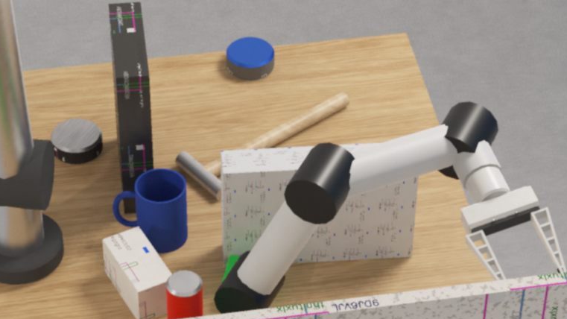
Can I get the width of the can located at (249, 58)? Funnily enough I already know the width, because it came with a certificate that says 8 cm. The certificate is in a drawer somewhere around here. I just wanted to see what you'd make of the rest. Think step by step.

Physical size ≈ 8.0 cm (your figure)
No estimate is needed, so the answer is 8.0 cm.
